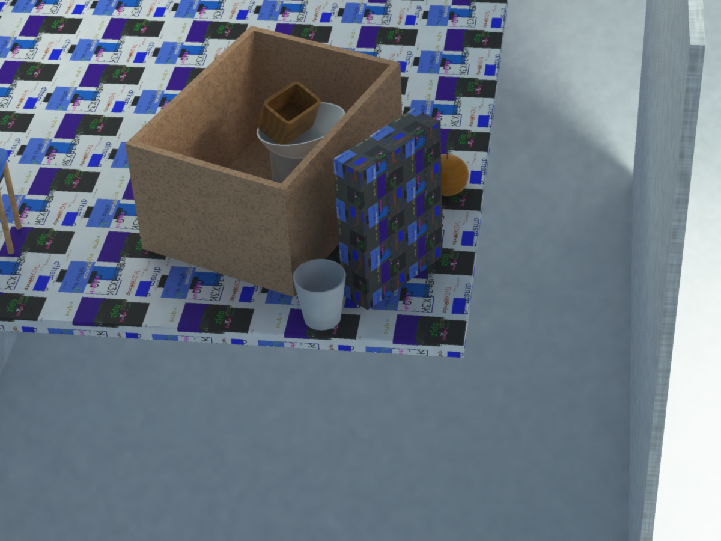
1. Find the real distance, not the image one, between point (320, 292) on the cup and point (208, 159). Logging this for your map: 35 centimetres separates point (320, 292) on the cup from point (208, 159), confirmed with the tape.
I get 35 centimetres.
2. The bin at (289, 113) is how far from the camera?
216 centimetres.
